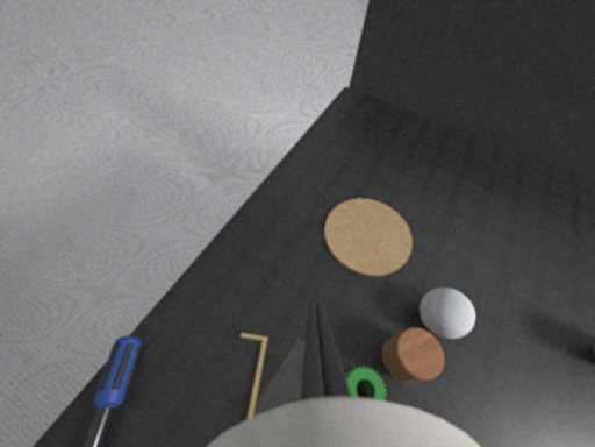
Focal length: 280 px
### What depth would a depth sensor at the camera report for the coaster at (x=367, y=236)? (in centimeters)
27.9

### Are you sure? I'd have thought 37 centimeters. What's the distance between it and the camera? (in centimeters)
27.9

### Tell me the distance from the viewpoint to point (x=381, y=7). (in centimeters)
38.1

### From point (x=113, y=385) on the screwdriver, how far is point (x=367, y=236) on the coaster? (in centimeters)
23.7

